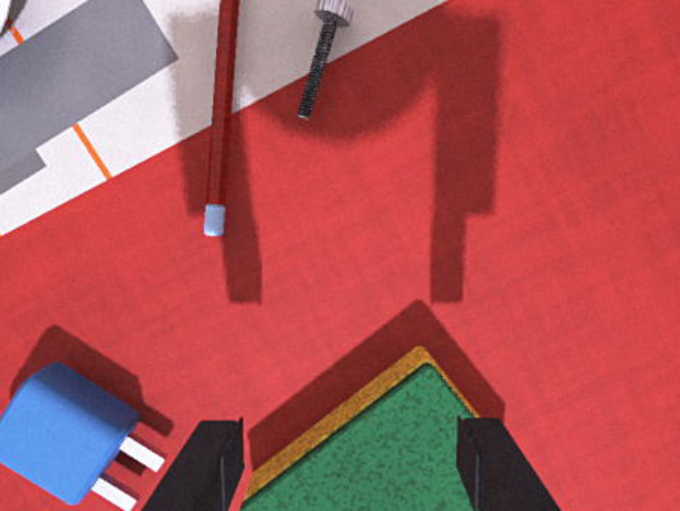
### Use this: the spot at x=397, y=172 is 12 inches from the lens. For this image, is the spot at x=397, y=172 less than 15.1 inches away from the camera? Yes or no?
yes

